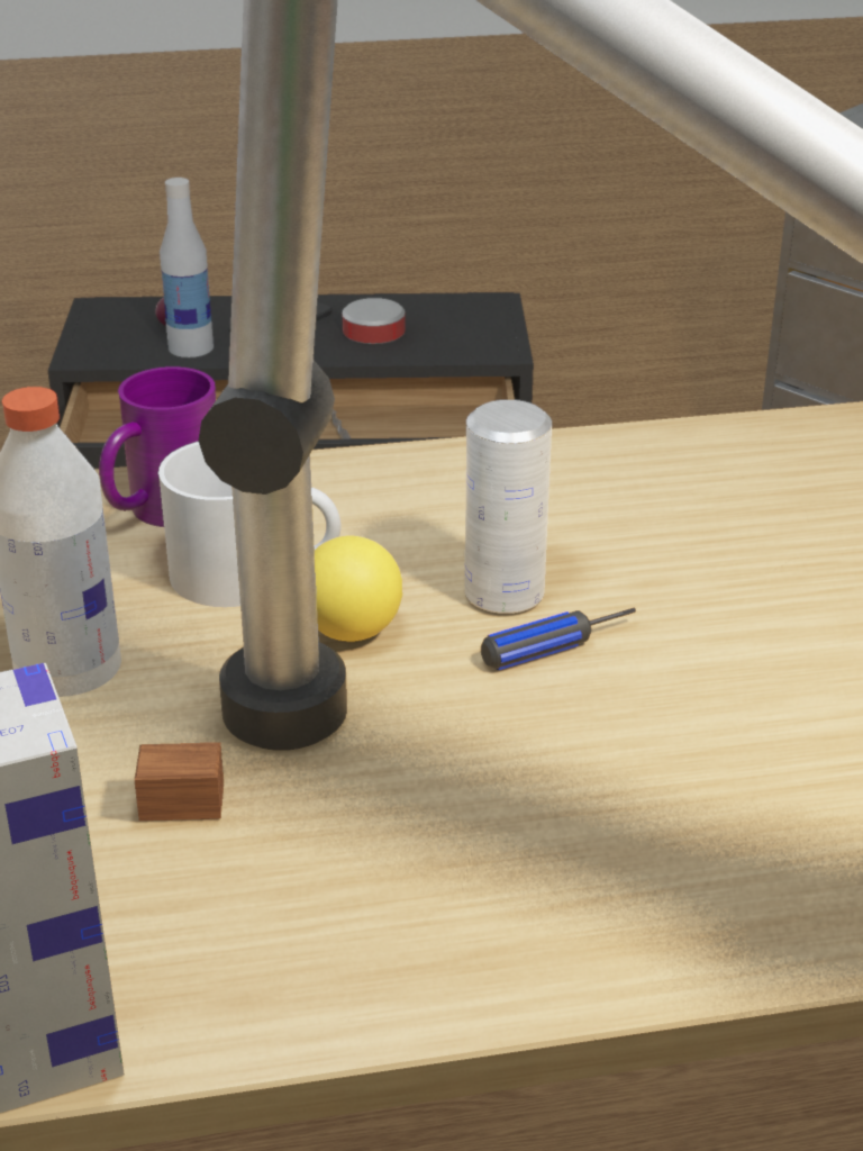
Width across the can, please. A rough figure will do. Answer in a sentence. I'd estimate 5 centimeters.
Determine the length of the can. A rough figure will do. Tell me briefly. 14 centimeters end to end.
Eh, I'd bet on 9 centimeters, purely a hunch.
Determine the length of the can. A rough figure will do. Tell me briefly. About 14 centimeters.
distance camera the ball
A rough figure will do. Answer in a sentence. I'd estimate 103 centimeters.
